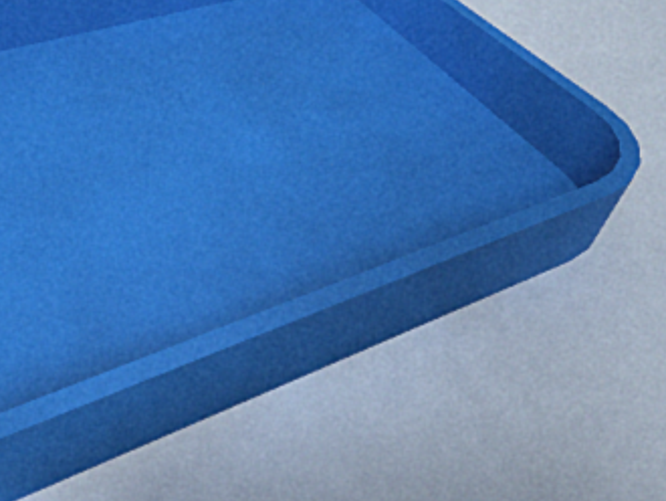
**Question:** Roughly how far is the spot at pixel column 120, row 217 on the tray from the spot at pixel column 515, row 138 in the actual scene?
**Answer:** Looks like 5.9 inches.

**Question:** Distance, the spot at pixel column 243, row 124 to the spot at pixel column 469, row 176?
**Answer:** About 3.4 inches.

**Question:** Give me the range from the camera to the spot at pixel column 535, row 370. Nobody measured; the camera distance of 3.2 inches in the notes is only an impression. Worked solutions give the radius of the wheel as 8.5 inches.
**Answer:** I'd estimate 7 inches.

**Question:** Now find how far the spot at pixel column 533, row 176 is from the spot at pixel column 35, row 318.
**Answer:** Around 6.9 inches.

